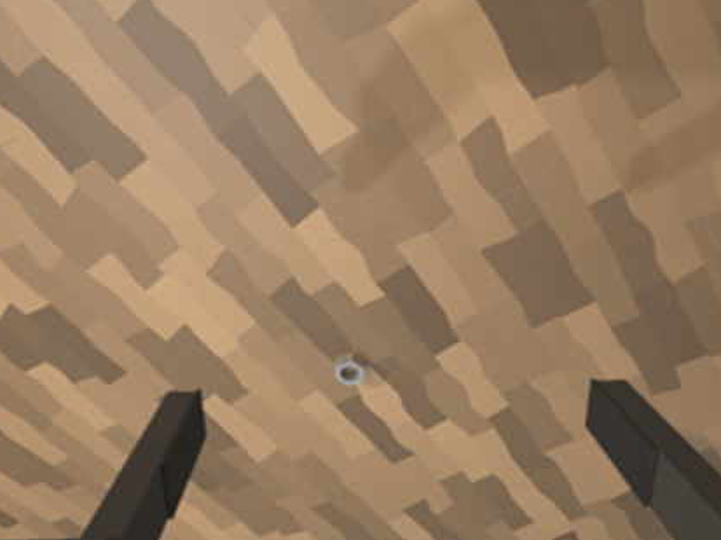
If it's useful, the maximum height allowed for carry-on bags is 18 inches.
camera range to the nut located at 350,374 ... 9.8 inches
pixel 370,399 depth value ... 10.2 inches
